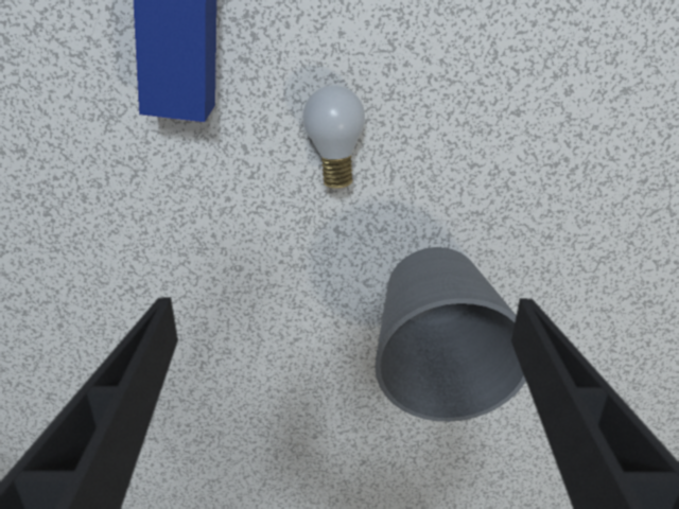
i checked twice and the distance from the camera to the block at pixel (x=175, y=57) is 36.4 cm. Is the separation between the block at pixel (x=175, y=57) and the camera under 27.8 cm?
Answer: No
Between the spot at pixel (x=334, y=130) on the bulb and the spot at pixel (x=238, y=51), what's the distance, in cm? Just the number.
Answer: 8.9
